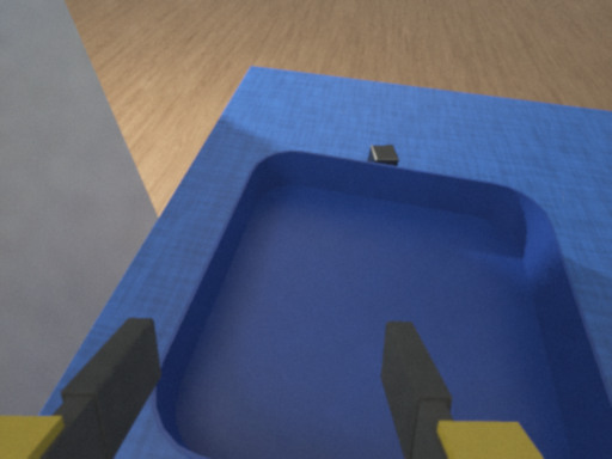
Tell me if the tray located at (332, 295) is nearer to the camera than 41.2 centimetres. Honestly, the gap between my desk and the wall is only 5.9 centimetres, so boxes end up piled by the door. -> Yes.
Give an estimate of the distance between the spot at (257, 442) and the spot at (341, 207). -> 21.6 centimetres.
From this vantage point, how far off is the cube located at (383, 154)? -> 36.8 centimetres.
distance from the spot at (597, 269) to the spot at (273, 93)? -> 43 centimetres.
